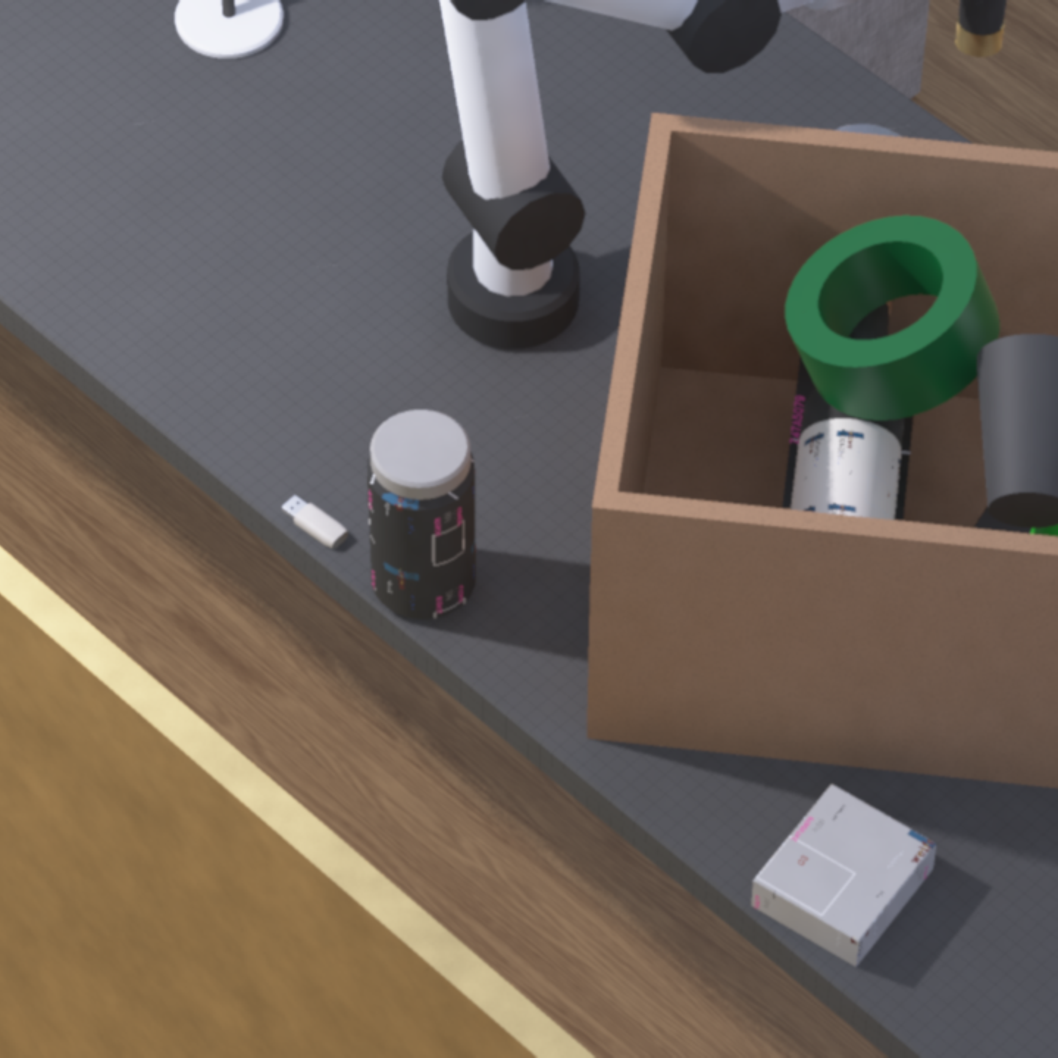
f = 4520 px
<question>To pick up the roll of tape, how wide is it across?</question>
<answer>Close to 0.11 metres.</answer>
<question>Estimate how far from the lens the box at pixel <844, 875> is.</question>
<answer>Depth: 2.58 metres.</answer>
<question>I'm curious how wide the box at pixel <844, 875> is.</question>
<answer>I'd estimate 0.08 metres.</answer>
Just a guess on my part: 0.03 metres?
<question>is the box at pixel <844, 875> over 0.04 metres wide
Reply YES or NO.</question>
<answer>YES</answer>
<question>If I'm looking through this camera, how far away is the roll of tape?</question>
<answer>Looks like 2.66 metres.</answer>
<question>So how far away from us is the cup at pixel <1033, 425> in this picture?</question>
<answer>2.55 metres.</answer>
